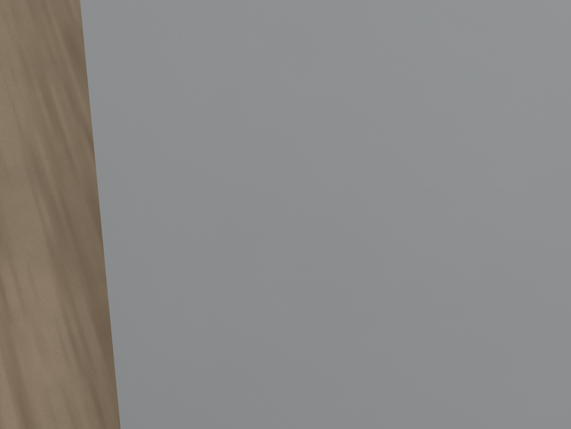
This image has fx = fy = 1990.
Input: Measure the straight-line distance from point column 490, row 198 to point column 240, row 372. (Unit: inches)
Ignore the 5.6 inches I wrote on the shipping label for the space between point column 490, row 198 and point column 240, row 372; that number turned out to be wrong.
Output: 4.8 inches
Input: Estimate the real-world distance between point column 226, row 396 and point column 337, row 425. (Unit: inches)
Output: 1.5 inches
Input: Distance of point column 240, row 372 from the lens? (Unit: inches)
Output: 22.5 inches
